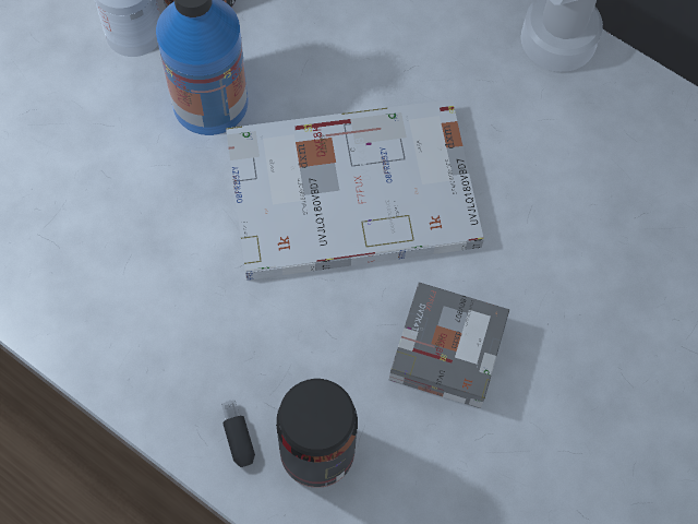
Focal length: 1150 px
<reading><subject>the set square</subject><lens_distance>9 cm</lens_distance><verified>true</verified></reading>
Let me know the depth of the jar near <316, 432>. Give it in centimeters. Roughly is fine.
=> about 83 cm
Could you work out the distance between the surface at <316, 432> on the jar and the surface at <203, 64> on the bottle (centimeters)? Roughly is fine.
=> about 32 cm
